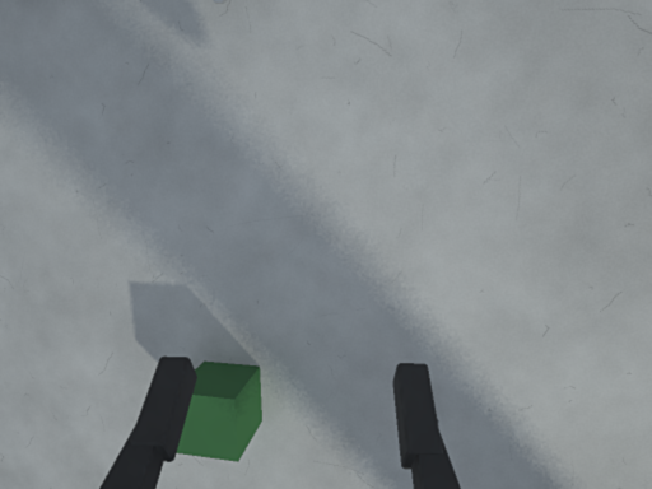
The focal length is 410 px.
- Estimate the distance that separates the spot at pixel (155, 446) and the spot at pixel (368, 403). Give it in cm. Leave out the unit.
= 15
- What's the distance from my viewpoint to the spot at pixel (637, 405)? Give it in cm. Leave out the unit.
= 20.4
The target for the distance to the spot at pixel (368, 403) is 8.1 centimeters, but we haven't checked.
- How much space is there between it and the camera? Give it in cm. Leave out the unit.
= 23.3
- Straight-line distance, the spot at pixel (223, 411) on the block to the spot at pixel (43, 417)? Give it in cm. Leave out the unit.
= 16.5
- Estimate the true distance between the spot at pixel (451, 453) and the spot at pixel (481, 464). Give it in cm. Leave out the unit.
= 1.7
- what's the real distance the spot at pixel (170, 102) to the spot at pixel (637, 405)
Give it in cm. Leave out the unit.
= 28.9
